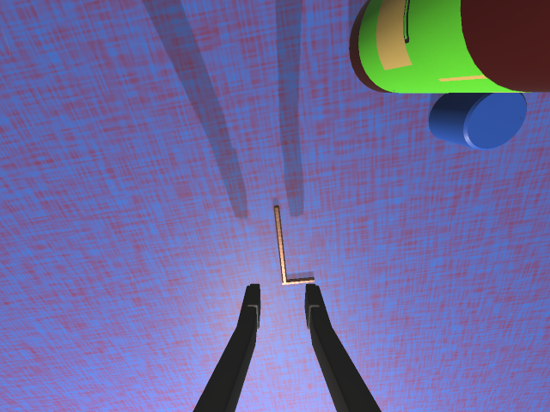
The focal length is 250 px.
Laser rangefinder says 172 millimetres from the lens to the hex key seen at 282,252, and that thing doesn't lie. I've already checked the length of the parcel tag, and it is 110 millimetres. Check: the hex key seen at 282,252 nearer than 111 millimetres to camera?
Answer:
no
